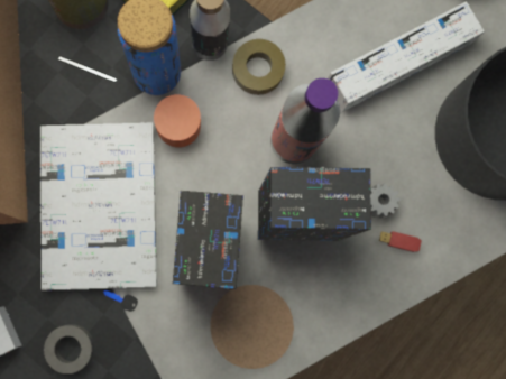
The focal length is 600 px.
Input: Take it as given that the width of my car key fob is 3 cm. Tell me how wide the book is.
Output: 13.7 cm.
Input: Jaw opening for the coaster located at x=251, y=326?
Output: 10.1 cm.
